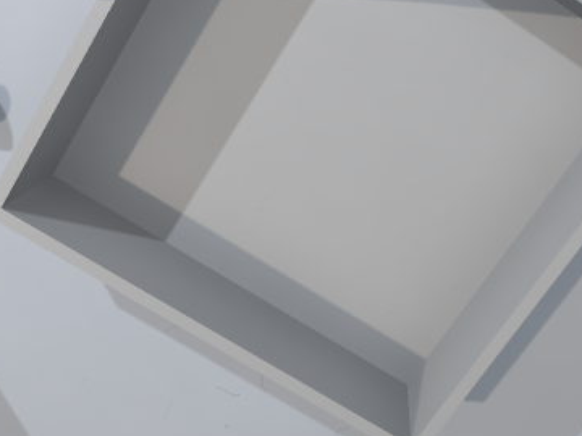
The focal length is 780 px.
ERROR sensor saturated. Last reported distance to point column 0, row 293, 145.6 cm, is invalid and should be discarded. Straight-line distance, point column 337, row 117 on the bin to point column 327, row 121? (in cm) 0.5
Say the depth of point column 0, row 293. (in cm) 41.8
